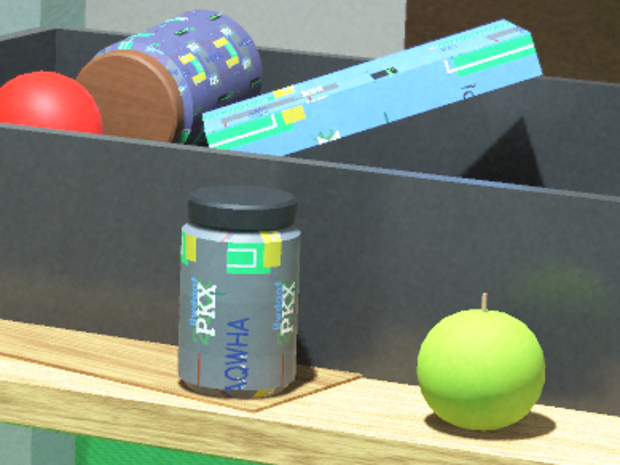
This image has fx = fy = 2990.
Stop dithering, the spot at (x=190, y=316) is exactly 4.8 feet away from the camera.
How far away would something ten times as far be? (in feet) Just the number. 48
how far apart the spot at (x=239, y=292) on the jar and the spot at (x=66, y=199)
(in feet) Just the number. 0.5
